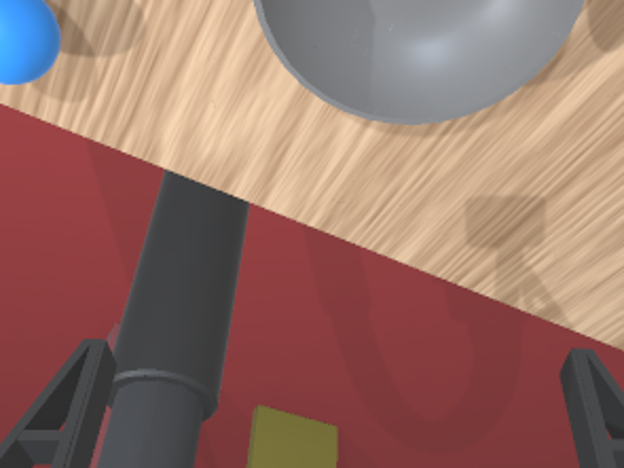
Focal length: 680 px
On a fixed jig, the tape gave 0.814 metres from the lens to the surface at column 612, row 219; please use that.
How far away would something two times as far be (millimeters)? 1628 mm.
